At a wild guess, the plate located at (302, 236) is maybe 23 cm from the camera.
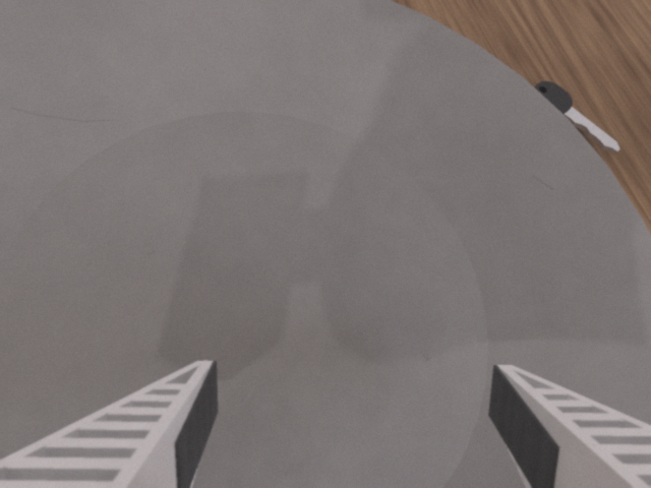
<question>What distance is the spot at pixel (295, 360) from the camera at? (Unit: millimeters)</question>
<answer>145 mm</answer>
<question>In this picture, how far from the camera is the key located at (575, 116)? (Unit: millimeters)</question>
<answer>216 mm</answer>
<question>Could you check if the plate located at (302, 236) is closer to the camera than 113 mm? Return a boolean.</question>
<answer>false</answer>
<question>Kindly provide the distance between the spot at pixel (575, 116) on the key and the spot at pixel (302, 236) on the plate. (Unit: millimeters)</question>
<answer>140 mm</answer>
